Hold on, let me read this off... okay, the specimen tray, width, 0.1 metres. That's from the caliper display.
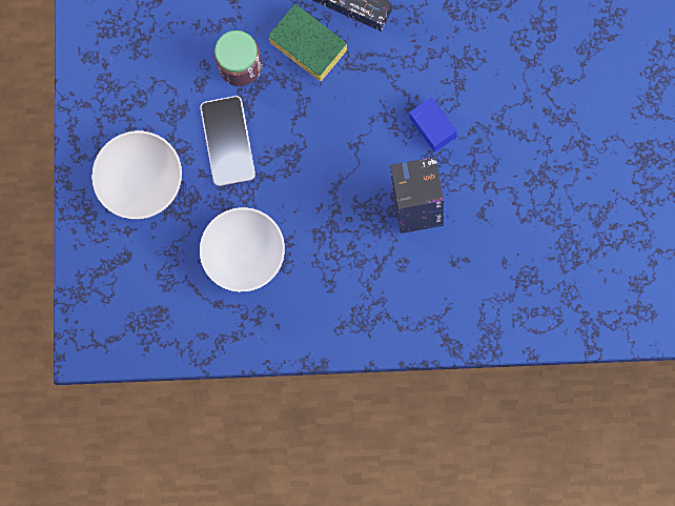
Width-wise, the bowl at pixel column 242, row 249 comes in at 0.13 metres.
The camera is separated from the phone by 3.91 metres.
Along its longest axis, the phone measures 0.14 metres.
